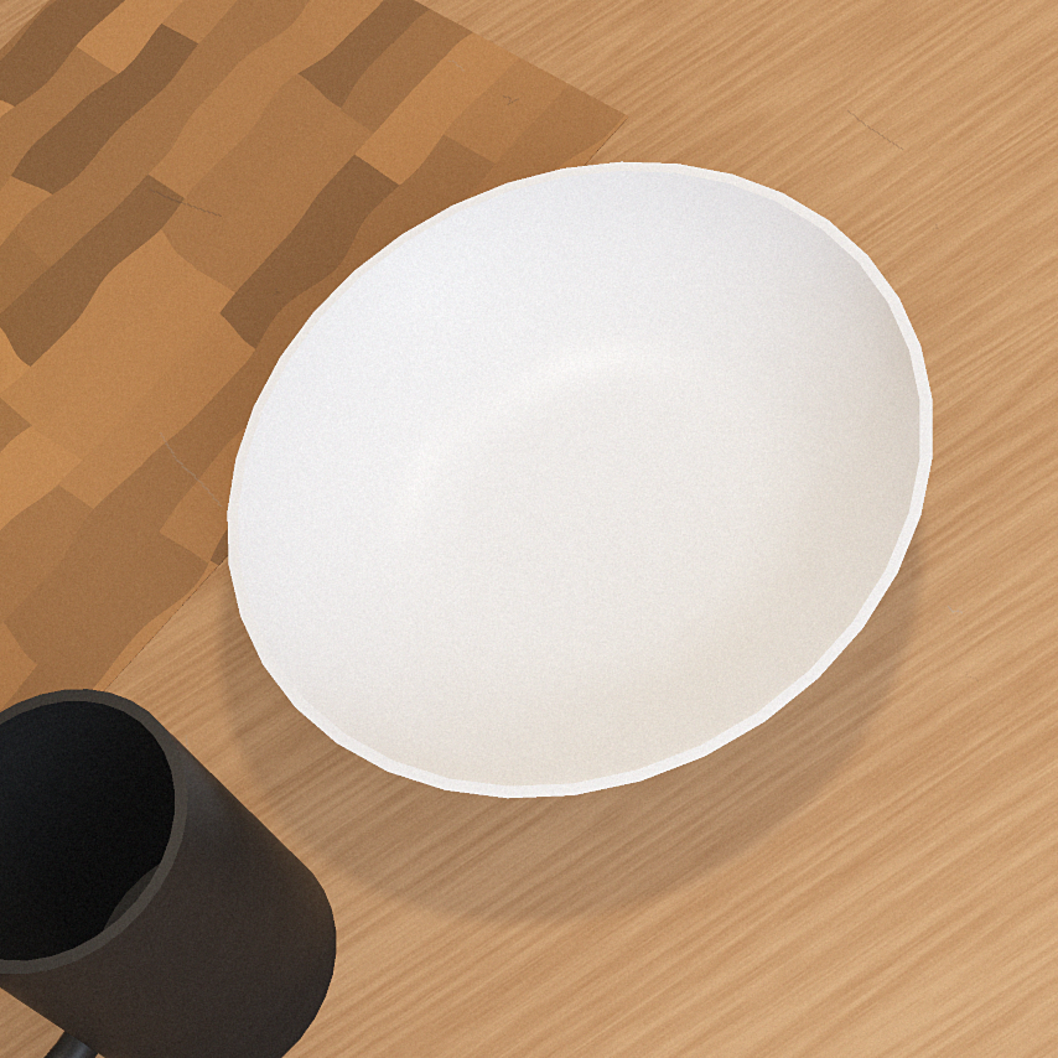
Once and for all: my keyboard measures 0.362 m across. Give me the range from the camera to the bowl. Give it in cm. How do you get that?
Physical size: about 18.4 cm
Endpoints: (289, 698), (871, 261)
Size in pixels = sqrt((871 - 289)^2 + (698 - 261)^2) = 728 px
Focal length: about 2390 px
Depth = focal length * physical size / size in pixels = 2390 * 18.4 / 728 = 60.4 cm
